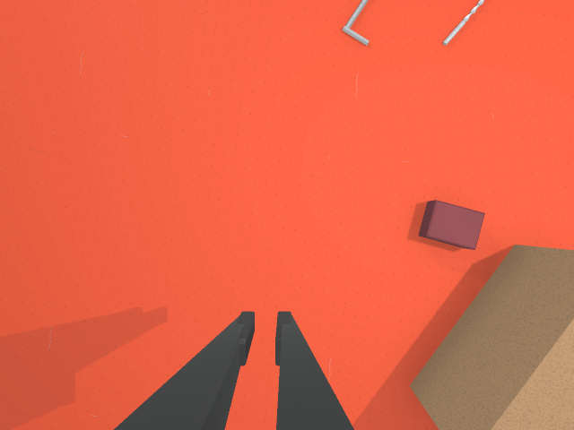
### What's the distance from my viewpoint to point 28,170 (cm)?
About 31.1 centimeters from the camera.

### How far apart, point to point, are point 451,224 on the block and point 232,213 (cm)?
~19.1 centimeters

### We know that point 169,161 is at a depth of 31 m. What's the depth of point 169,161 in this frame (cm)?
It looks closer to 30.6 centimeters, so I'd double-check that 31 m.

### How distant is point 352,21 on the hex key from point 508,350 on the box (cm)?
Straight line: 29.6 centimeters.

